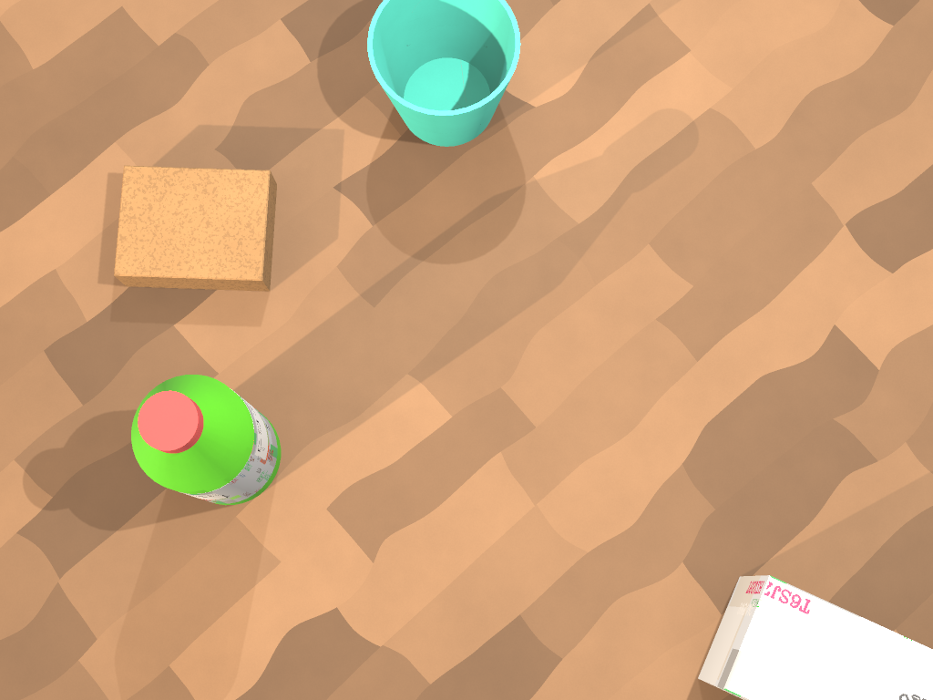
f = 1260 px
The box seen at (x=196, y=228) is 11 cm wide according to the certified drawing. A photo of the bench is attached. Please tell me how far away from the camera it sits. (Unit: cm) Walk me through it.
True size = 11.0 cm (as stated)
Opposite edges: (118, 225), (273, 230)
Apparent size = √((273 − 118)² + (230 − 225)²) = 155 px
Distance from the camera = focal length × true size ÷ apparent size = 1260 × 11.0 ÷ 155 = 89.4 cm
